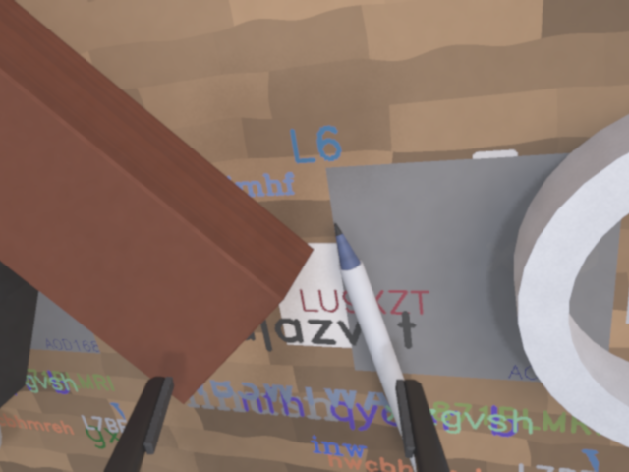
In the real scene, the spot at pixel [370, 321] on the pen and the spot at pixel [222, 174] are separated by 2.8 inches, point to point.
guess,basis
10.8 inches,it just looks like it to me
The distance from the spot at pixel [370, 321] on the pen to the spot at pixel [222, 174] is 2.8 inches.
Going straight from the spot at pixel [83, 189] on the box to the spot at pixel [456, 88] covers 4.4 inches.
